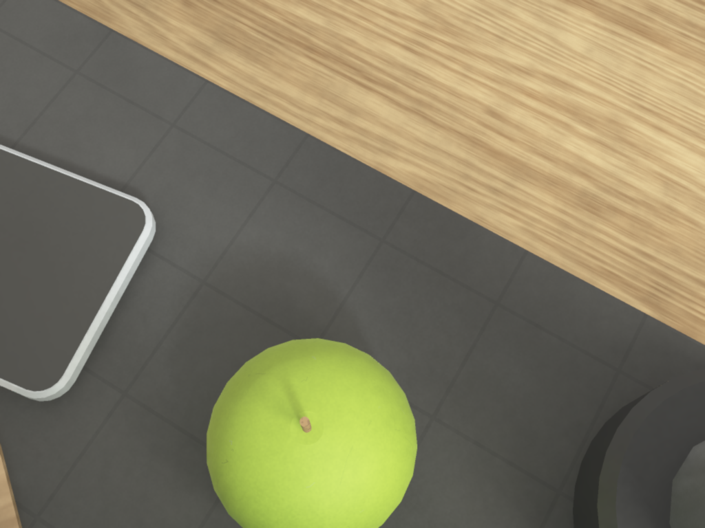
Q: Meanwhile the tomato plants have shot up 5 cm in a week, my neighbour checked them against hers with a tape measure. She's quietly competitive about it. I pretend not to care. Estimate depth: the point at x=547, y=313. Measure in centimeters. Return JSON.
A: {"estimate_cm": 27.8}
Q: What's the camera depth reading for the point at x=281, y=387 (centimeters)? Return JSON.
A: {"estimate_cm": 21.3}
